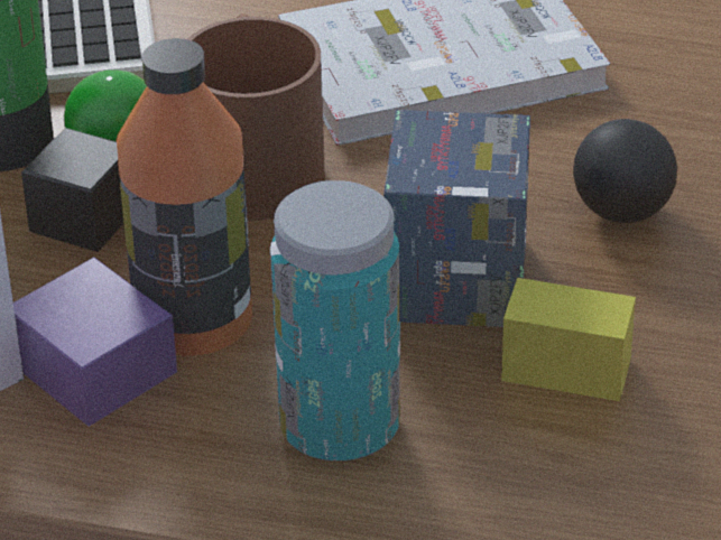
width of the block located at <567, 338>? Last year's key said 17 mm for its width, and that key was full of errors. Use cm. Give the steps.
Distance from the camera ≈ 107.4 cm
Endpoints: (503, 328), (630, 349)
Span in pixels = sqrt((630 - 503)^2 + (349 - 328)^2) = 129 px
Focal length ≈ 2150 px
True span = distance from the camera * span in pixels / focal length = 107.4 * 129 / 2150 = 6.4 cm
